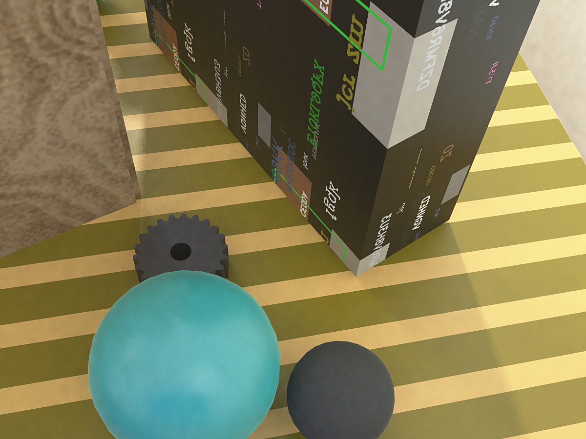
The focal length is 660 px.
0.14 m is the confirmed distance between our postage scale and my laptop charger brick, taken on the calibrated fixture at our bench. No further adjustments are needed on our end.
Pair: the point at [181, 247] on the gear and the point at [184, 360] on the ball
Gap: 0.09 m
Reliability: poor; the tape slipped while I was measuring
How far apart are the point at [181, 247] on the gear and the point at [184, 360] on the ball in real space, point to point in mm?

92 mm

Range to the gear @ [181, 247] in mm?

288 mm

